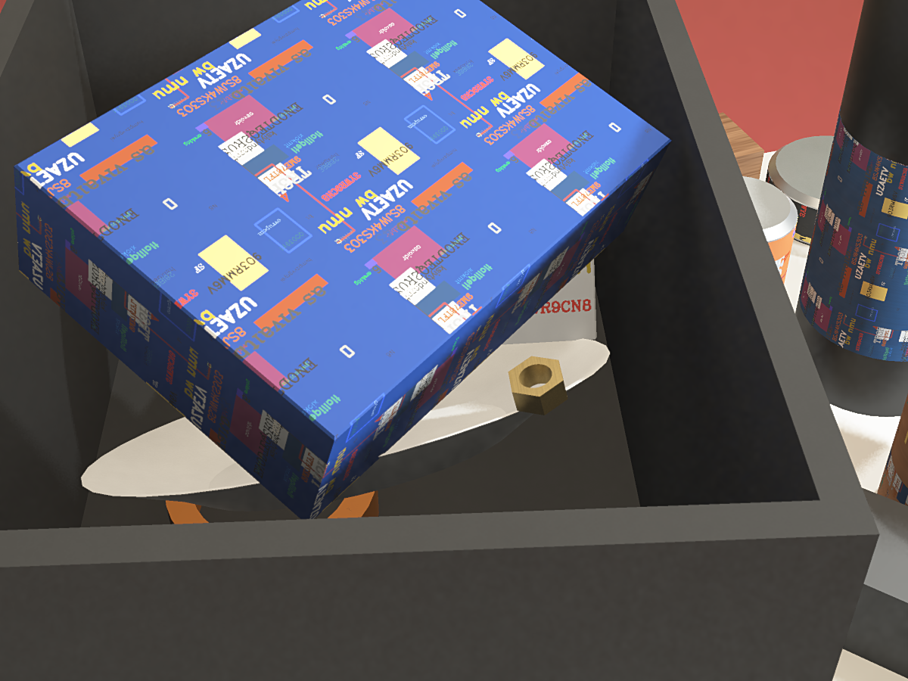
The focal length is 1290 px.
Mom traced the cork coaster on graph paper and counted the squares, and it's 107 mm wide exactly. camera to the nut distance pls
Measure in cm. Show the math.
True size ≈ 1.9 cm
Edges: (511, 392), (563, 379)
Size in pixels = √((563 - 511)² + (392 - 379)²) = 54 px
Depth = focal length · true size / size in pixels = 1290 · 1.9 / 54 = 45.4 cm
